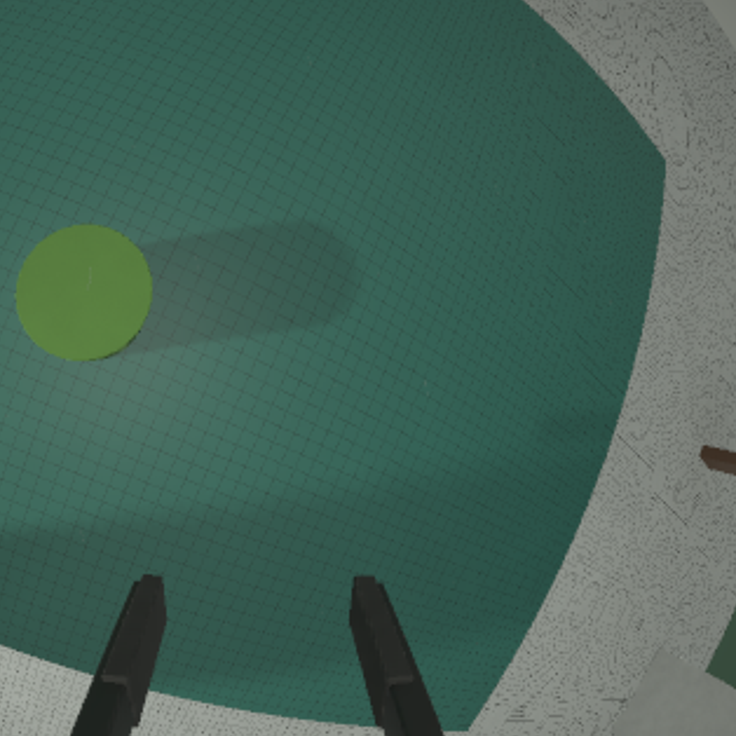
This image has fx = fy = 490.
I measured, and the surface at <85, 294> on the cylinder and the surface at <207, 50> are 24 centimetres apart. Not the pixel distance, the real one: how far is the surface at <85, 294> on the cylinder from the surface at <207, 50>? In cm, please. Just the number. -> 24
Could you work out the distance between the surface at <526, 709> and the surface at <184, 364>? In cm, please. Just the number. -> 280.3
